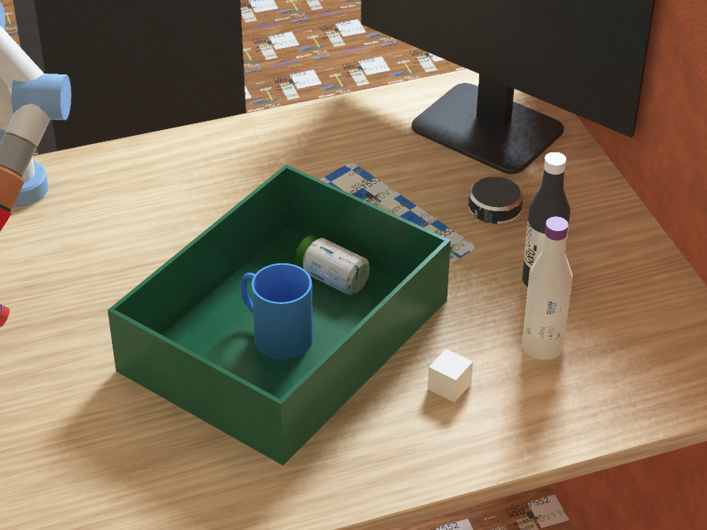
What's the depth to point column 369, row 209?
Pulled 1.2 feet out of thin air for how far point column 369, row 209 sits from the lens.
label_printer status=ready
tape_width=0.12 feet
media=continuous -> About 7.6 feet
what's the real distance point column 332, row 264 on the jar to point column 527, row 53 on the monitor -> About 1.6 feet
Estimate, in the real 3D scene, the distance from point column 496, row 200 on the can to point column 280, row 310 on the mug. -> About 1.5 feet
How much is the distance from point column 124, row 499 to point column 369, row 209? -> About 1.9 feet
